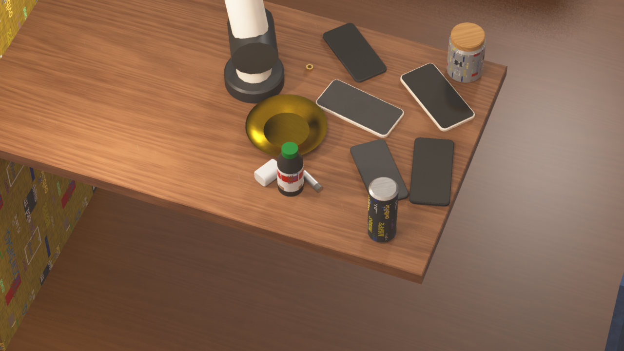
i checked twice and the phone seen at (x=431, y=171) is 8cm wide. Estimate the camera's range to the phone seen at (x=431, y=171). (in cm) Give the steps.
True size ≈ 8.0 cm (your figure)
Opposite edges: (411, 170), (451, 173)
Size in pixels = √((451 - 411)² + (173 - 170)²) = 40 px
Focal length ≈ 1780 px
Depth = focal length × true size / size in pixels = 1780 × 8.0 / 40 = 356.0 cm
